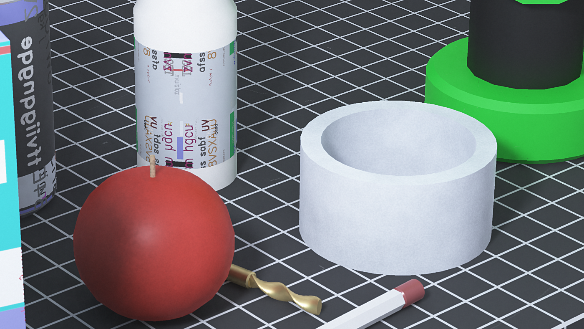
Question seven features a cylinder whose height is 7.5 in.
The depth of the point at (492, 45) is 40.8 in.
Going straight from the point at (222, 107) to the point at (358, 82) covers 6.5 in.
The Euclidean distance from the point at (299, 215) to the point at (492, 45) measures 5.9 in.
